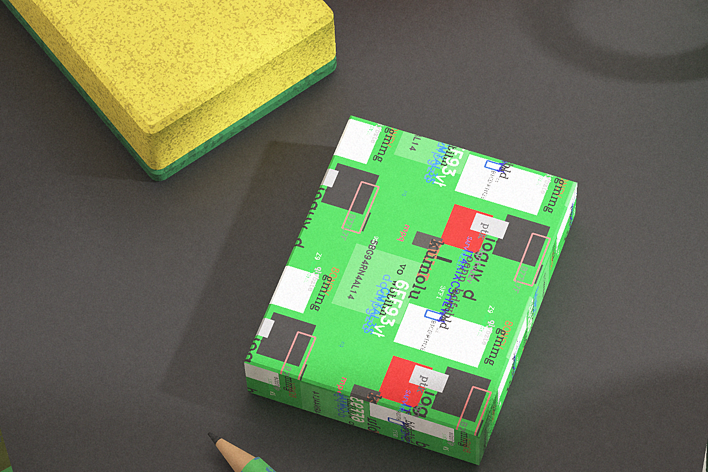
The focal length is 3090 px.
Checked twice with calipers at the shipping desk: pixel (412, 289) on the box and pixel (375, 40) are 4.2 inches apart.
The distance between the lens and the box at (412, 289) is 36.8 inches.
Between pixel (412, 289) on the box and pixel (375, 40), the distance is 4.2 inches.
